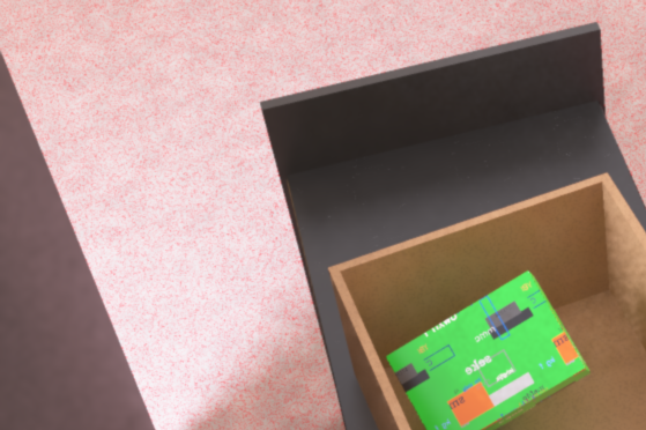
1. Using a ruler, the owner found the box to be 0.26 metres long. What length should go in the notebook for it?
It's 0.26 metres long.
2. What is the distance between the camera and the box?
2.56 metres from the camera.
